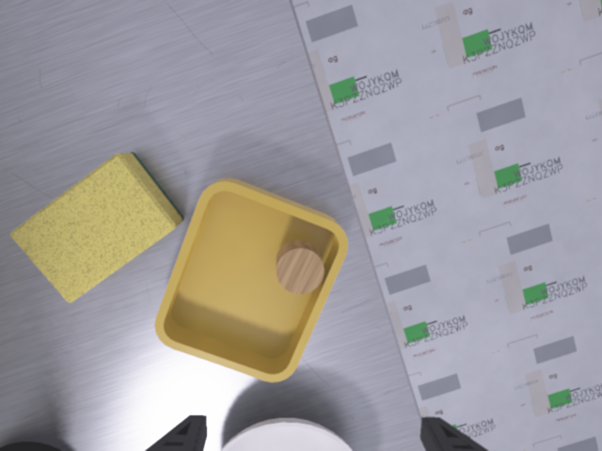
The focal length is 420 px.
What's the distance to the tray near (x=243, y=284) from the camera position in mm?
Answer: roughly 302 mm
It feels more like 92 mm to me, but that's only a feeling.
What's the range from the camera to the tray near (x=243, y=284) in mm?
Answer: roughly 302 mm
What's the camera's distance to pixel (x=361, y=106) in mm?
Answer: roughly 1112 mm
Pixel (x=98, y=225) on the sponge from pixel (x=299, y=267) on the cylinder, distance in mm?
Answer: roughly 130 mm
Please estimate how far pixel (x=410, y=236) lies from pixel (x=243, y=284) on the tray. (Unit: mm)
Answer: roughly 953 mm
